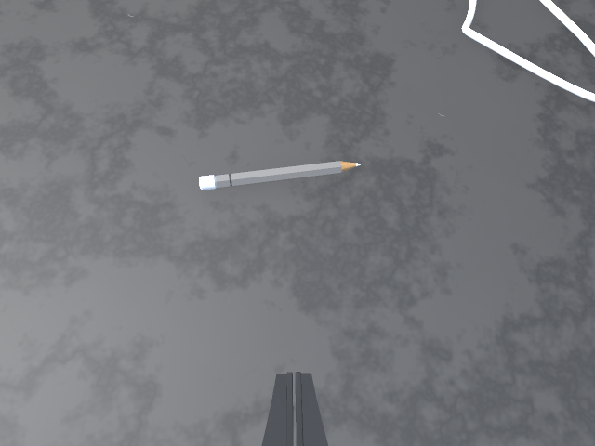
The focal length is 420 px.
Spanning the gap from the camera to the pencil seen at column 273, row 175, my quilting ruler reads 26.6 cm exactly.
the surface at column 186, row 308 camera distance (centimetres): 23.9
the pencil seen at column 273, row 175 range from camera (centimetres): 26.6
